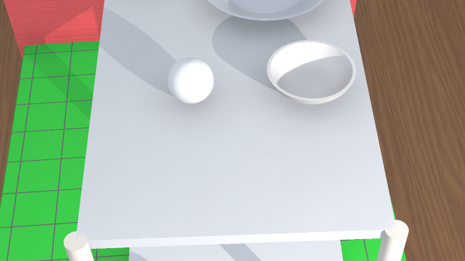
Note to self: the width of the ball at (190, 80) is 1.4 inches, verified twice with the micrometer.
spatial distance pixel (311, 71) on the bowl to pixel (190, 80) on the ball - 4.3 inches.
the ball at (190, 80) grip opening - 1.4 inches.
